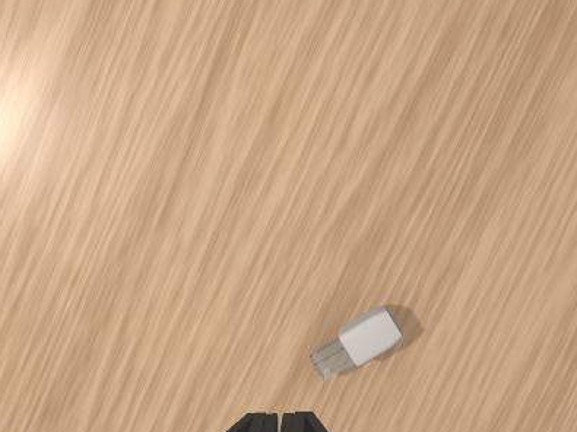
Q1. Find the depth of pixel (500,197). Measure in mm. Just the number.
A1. 222

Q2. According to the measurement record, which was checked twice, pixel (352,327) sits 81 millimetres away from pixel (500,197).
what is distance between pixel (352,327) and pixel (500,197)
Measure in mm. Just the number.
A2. 81

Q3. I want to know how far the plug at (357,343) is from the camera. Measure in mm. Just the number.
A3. 224

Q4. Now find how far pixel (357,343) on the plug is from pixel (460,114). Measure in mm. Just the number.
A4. 102

